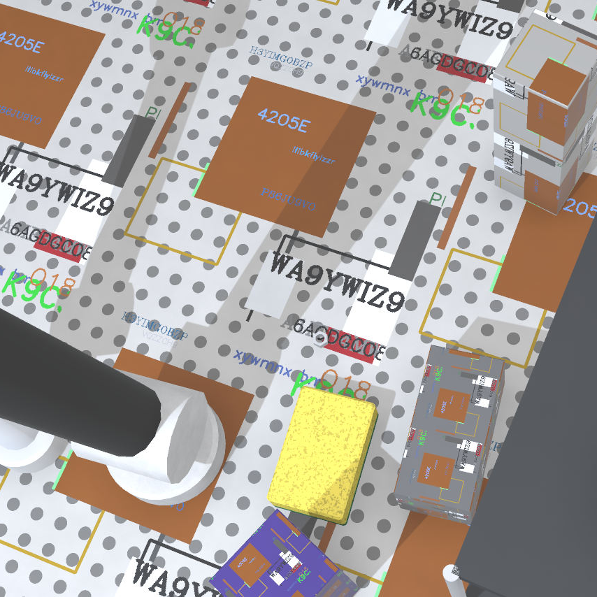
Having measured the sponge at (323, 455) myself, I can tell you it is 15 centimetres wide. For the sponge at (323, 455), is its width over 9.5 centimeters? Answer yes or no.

yes

